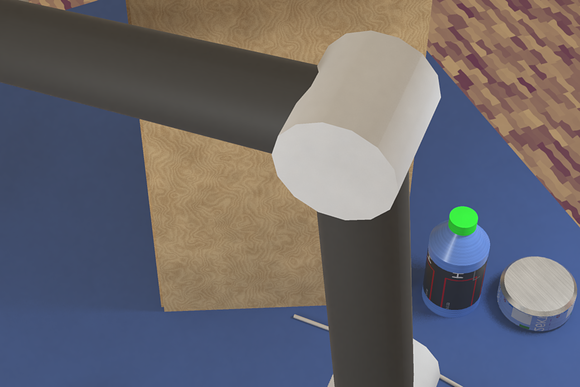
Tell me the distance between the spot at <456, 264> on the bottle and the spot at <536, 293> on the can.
0.11 metres
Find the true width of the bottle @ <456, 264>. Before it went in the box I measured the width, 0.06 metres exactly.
0.06 metres
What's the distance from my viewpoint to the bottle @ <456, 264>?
1.24 metres
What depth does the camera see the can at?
1.28 metres
